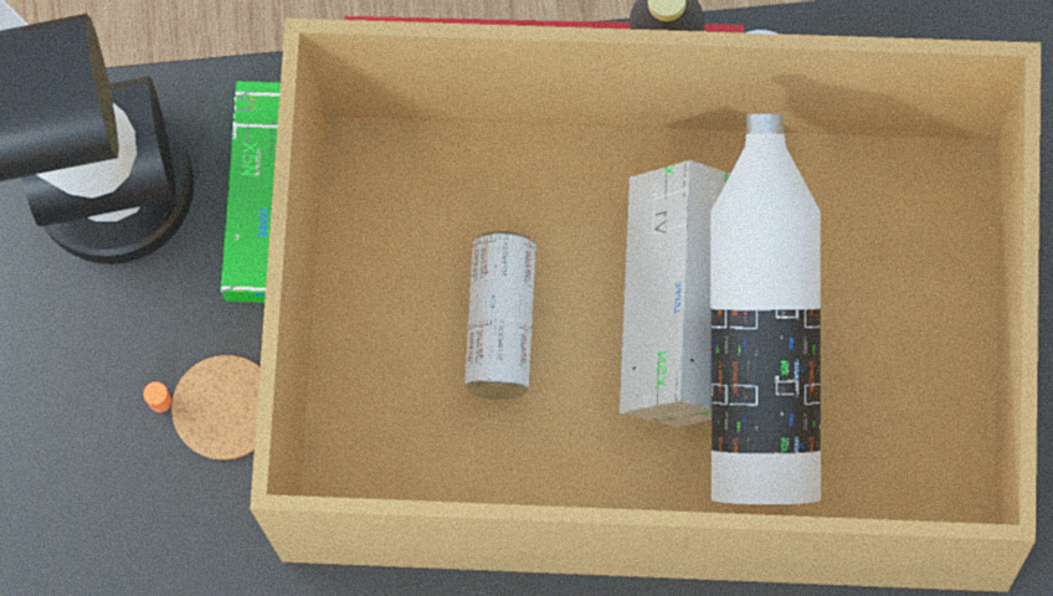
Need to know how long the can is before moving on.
Probably 14 cm.
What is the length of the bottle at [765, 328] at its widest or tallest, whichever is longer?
Roughly 31 cm.
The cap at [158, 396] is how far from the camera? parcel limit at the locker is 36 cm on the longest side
Maybe 282 cm.
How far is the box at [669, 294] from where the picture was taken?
277 cm or so.
